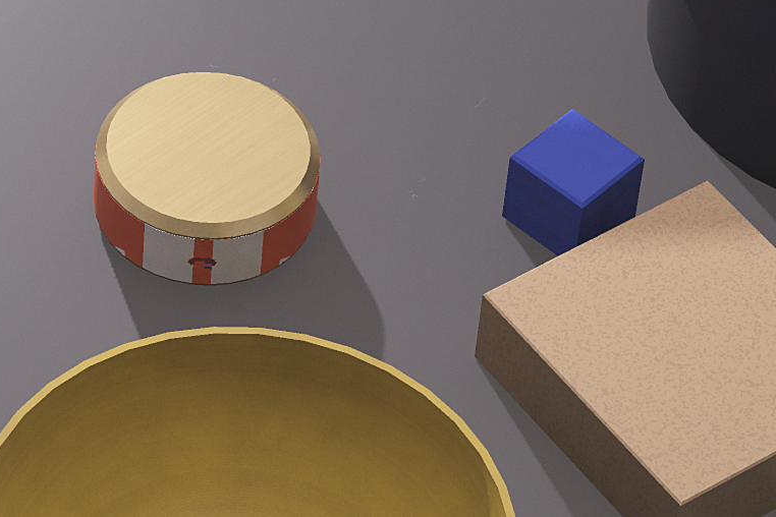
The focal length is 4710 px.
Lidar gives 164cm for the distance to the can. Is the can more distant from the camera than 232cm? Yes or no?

no

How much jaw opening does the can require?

8cm

